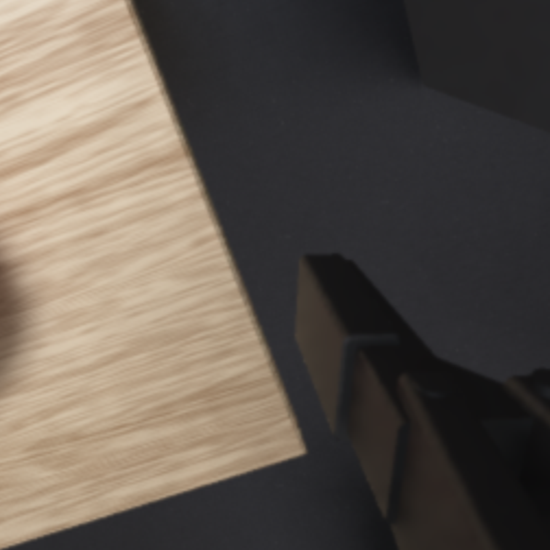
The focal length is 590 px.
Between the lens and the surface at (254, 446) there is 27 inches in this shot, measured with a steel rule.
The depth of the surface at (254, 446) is 27 inches.
